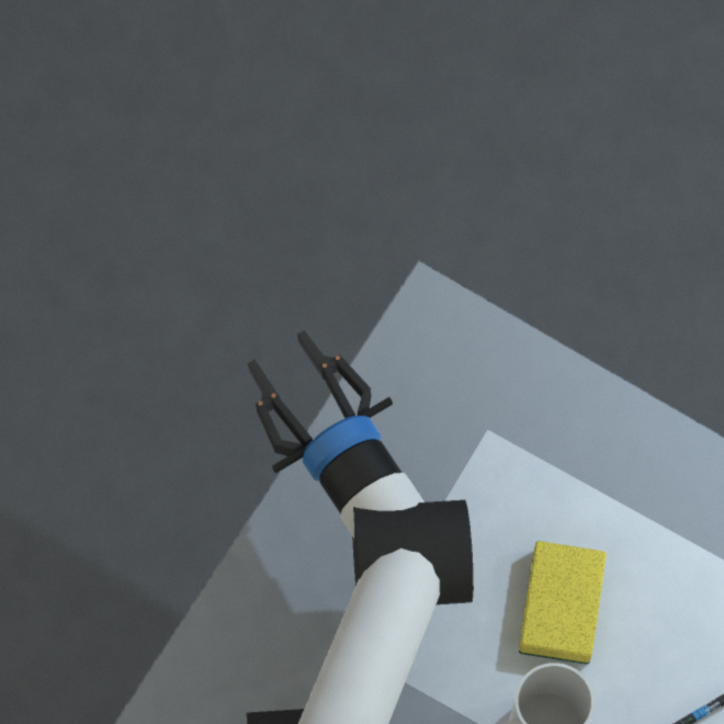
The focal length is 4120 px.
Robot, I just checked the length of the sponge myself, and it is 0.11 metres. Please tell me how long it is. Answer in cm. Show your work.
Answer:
Actual size = 11.0 cm (from the question)
Answer: 11.0 cm
